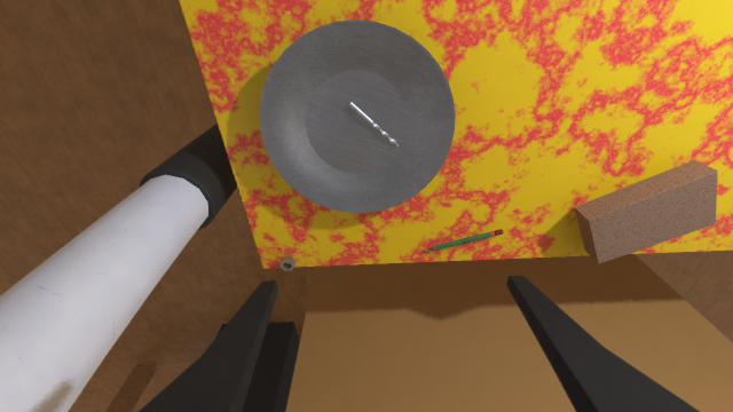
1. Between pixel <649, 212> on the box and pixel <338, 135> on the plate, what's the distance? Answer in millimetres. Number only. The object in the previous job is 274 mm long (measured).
383
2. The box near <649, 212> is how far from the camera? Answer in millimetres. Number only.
370
